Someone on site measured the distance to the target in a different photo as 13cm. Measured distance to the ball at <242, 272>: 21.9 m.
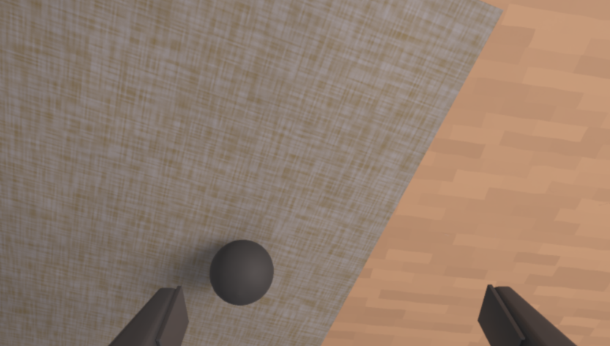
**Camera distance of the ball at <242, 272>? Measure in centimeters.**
About 21.9cm, going by the photo. Is 21.9 m a typo?

